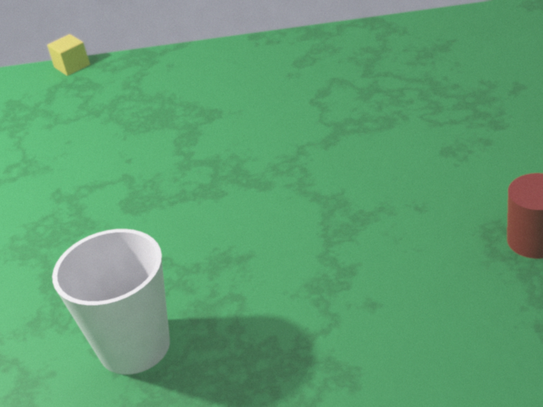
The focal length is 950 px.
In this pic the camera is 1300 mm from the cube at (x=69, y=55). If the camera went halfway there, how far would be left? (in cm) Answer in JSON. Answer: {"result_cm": 65}
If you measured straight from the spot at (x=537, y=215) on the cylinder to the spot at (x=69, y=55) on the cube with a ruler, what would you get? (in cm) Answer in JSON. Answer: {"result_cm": 70.7}
